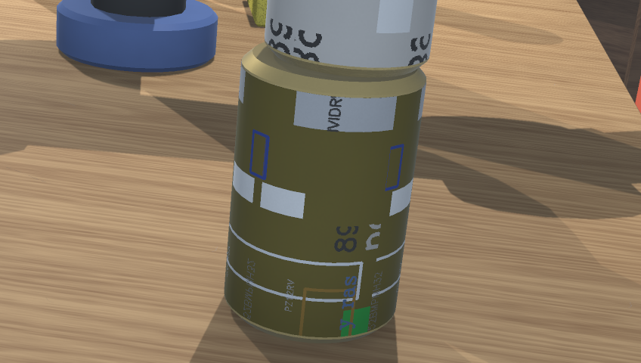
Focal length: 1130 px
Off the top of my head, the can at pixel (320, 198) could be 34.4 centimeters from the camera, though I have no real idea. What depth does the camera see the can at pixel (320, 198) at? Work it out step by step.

True size ≈ 10.9 cm
Endpoints: (297, 340), (333, 75)
Size in the image = √((333 − 297)² + (340 − 75)²) = 267 px
Distance from the camera = focal length × true size ÷ size in the image = 1130 × 10.9 ÷ 267 = 46.1 cm
